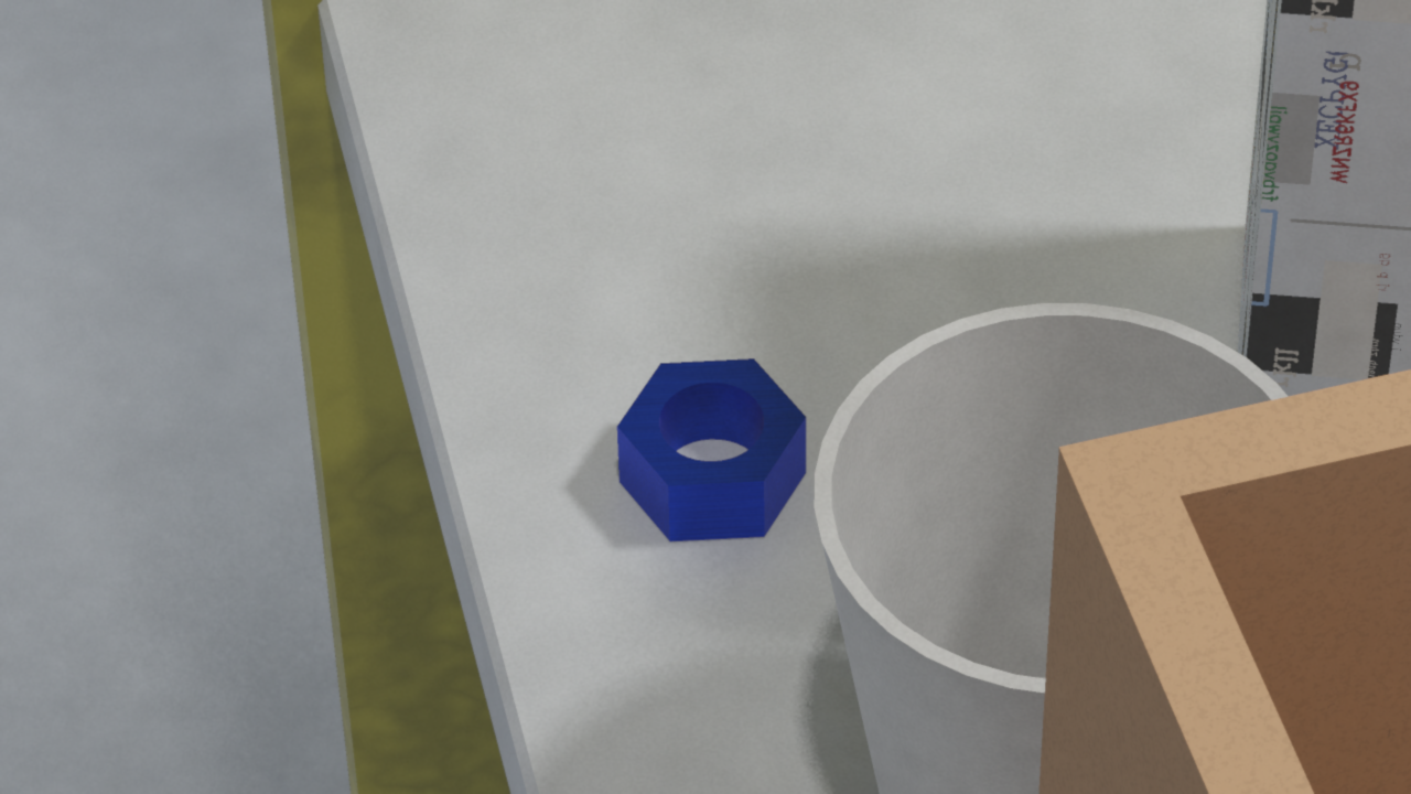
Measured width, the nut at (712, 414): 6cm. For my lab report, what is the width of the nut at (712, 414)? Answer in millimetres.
60
